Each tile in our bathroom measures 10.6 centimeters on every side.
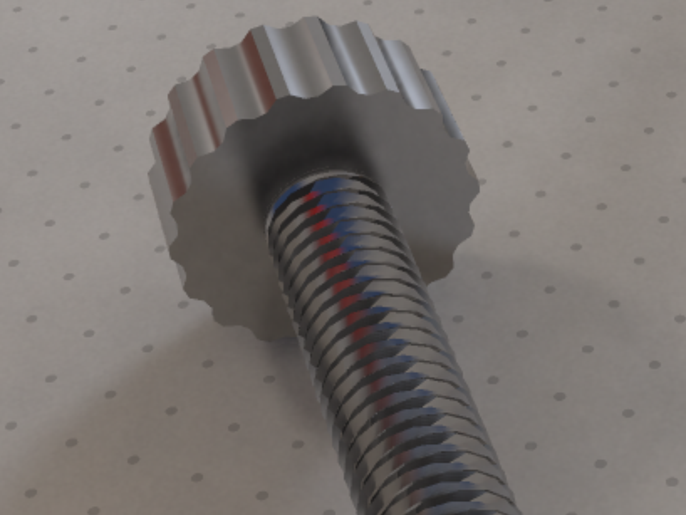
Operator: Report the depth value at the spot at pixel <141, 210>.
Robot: 30.5 centimeters
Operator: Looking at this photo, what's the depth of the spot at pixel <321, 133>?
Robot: 25.9 centimeters
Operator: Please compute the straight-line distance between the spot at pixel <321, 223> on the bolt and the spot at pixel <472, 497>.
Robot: 4.8 centimeters
